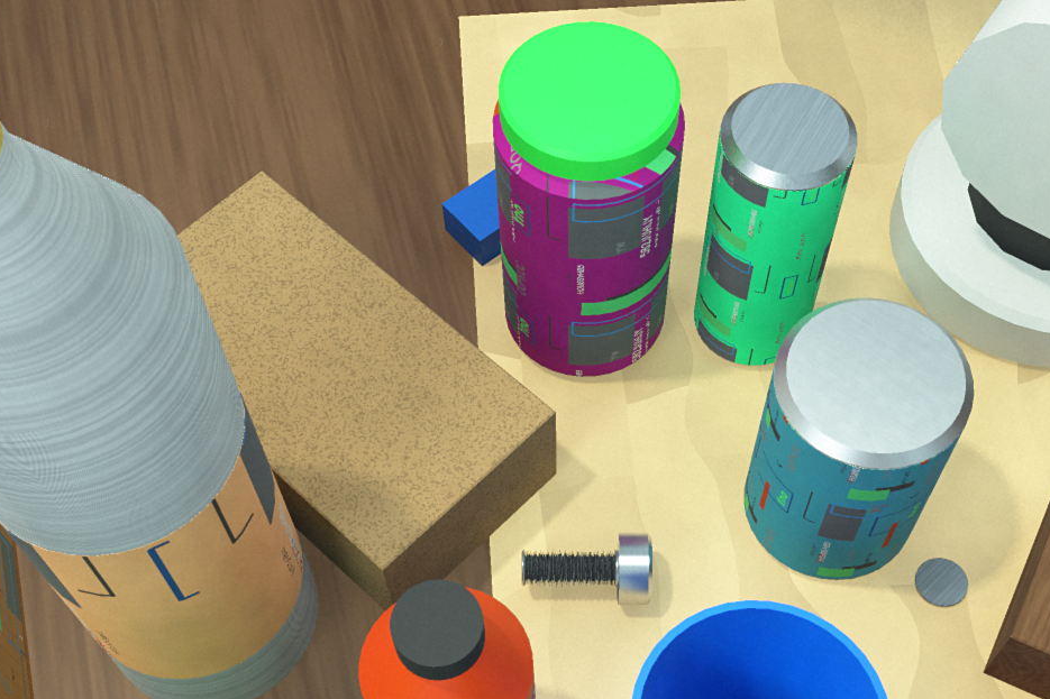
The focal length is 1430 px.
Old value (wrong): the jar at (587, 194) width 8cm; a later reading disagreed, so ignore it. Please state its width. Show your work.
Depth ≈ 56.4 cm
Edge pixels: (498, 199), (676, 199)
Span in pixels = 676 - 498 = 178 px
True span = depth × span in pixels / focal length = 56.4 × 178 / 1430 = 7.0 cm
